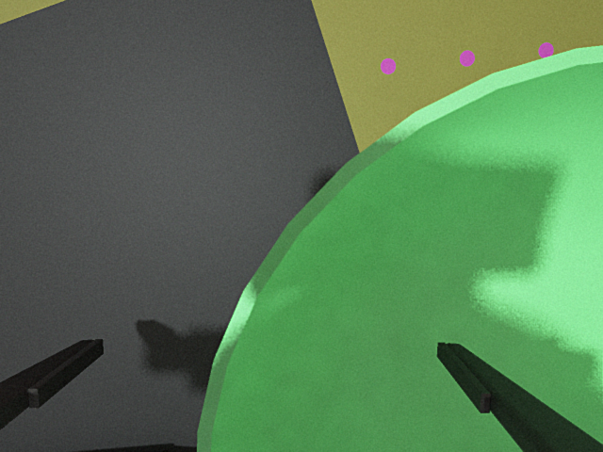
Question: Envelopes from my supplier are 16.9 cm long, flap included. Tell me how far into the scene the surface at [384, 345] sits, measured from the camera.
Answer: 11.6 cm

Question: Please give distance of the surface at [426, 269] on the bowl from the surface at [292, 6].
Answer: 9.7 cm

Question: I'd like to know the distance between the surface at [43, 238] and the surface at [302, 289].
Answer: 9.4 cm

